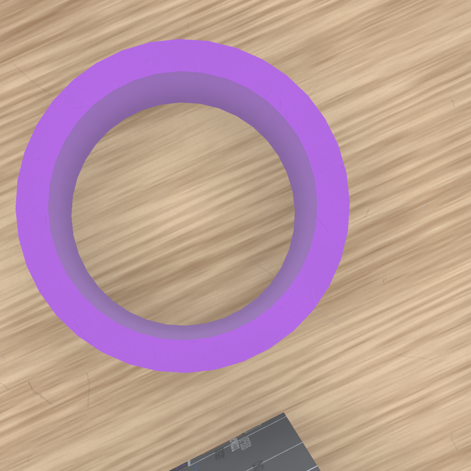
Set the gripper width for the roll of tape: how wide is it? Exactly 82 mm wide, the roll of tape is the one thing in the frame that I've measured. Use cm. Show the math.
Physical size = 8.2 cm, as given
No estimate is needed, so the answer is 8.2 cm.
